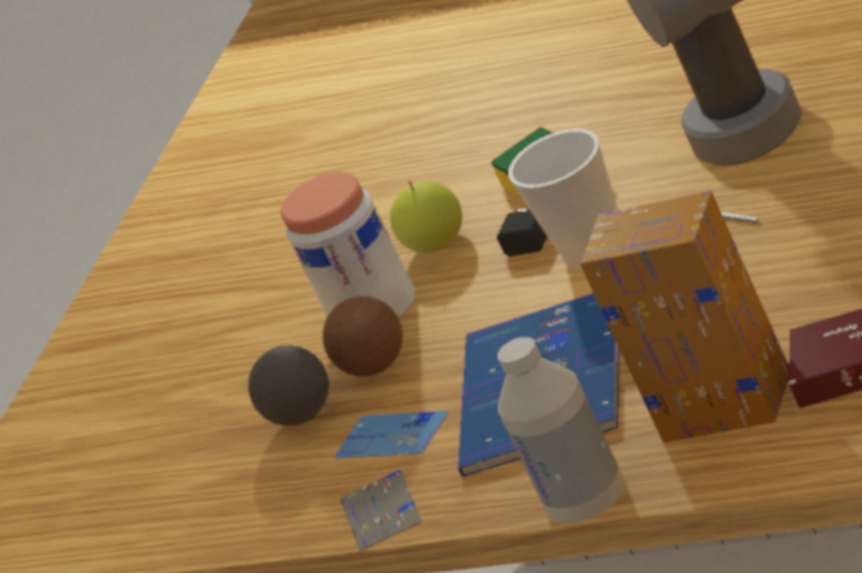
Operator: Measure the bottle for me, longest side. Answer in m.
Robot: 0.15m
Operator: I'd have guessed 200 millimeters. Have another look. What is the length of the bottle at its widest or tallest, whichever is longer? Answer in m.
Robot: 0.15m
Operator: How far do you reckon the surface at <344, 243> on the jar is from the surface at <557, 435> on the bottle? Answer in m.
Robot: 0.41m
